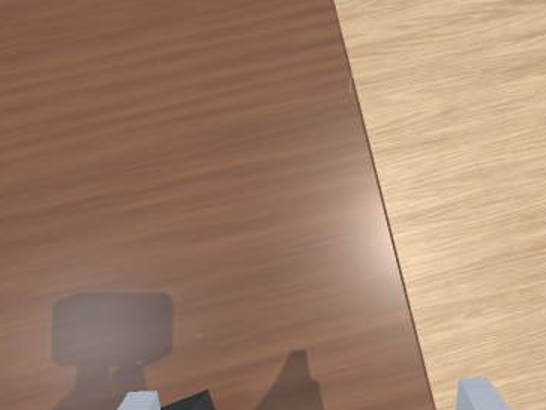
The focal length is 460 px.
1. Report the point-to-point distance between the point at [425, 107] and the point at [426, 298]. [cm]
51.8
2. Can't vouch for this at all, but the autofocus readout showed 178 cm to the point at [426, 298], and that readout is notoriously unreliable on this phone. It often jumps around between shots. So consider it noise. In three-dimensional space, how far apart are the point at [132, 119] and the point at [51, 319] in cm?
12.6
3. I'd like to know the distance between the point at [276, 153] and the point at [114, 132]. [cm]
9.7
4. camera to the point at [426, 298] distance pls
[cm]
117.3
